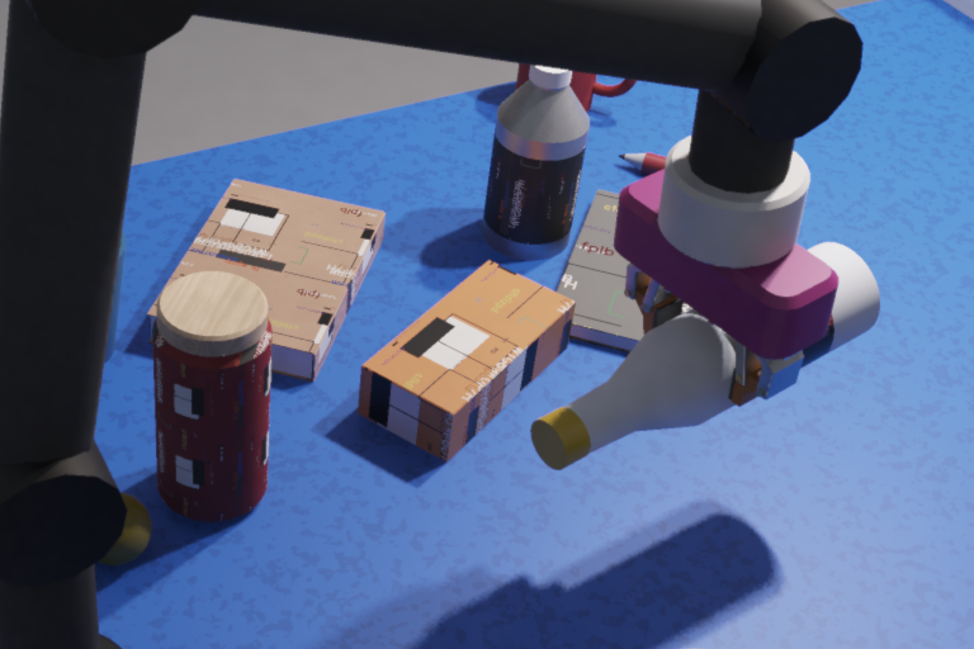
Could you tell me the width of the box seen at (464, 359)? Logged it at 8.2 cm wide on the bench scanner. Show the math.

Real size ≈ 8.2 cm (your figure)
Answer: 8.2 cm
